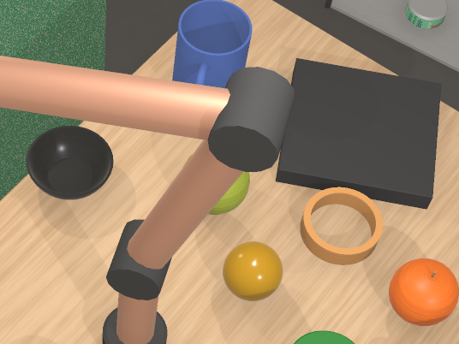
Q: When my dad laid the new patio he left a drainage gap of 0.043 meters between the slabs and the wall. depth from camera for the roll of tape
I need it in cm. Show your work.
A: Actual span ≈ 9.1 cm
Edge pixels: (305, 208), (376, 243)
Span in the image = √((376 - 305)² + (243 - 208)²) = 79 px
Focal length ≈ 1100 px
Depth = focal length · actual span / span in the image = 1100 · 9.1 / 79 = 126.7 cm
